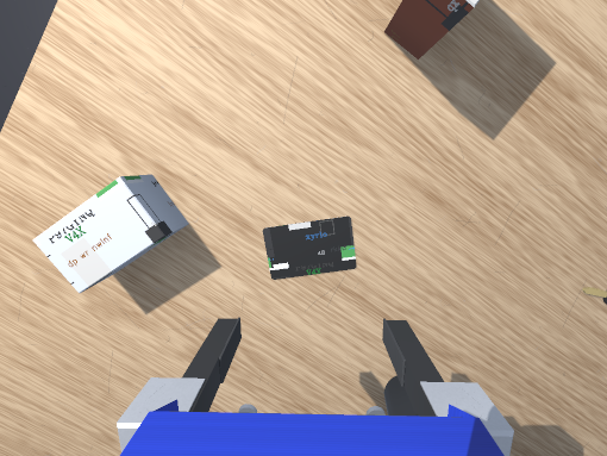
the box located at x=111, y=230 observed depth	23 cm.
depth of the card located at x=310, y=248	28 cm.
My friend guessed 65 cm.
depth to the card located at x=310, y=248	28 cm.
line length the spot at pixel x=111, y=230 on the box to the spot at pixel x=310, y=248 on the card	17 cm.
